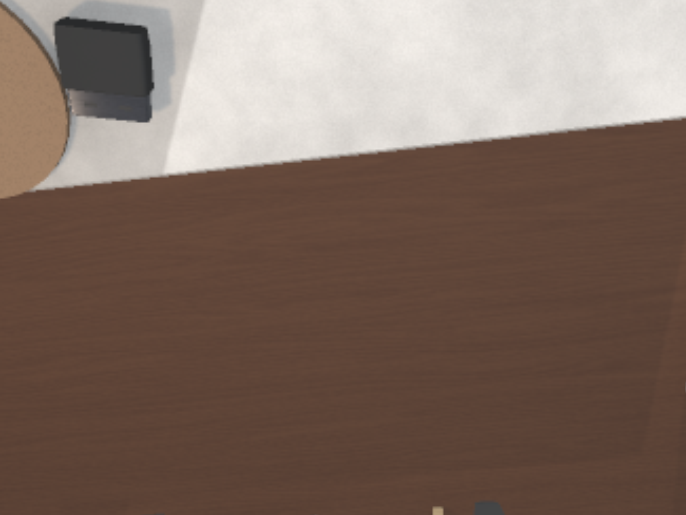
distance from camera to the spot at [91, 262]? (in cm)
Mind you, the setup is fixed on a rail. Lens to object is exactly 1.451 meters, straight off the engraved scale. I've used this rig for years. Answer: 145.1 cm
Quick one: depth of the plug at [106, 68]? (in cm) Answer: 26.4 cm
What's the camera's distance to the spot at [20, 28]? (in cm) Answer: 26.6 cm
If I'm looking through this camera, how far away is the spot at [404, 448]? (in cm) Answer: 174.8 cm
